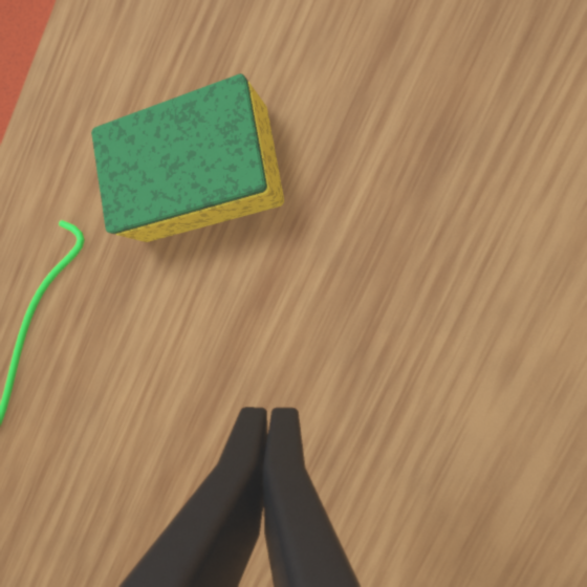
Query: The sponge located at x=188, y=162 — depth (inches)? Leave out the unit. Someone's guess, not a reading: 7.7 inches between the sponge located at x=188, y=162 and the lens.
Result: 9
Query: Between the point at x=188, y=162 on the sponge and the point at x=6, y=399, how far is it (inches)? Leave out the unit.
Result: 8.8
